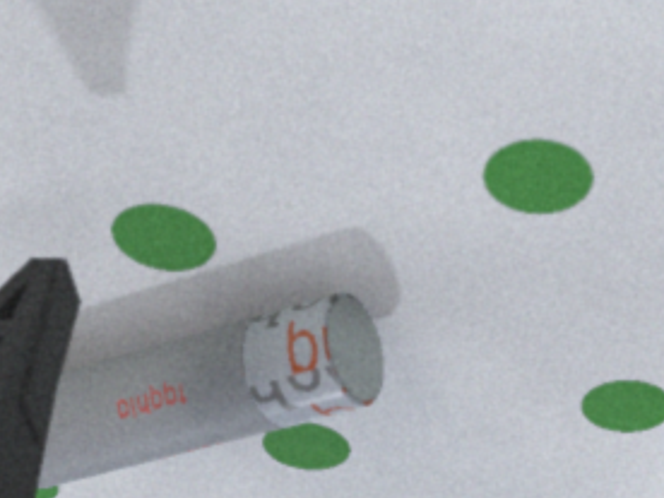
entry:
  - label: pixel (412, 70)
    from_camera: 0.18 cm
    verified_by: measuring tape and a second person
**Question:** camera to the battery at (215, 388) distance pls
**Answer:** 17.7 cm.

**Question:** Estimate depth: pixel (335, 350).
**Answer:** 17.1 cm.

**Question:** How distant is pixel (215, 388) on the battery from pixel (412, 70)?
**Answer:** 5.1 cm.

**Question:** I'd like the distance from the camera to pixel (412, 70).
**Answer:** That 0.18 cm doesn't fit this picture. I'd estimate 14.9 cm.

